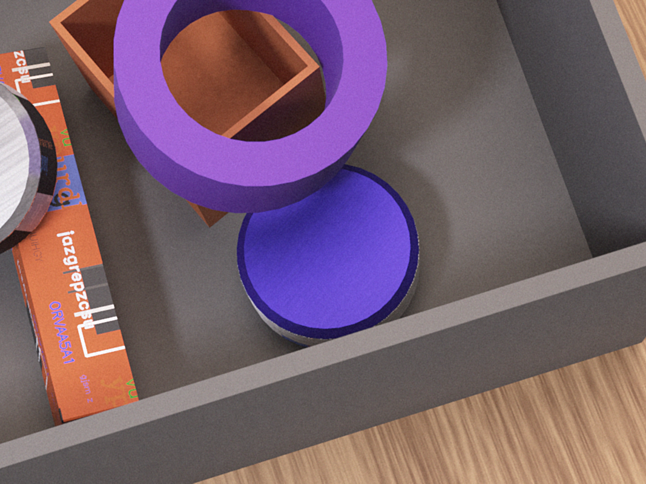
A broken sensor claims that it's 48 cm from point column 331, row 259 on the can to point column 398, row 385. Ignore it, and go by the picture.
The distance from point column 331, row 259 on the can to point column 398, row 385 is 8.9 cm.
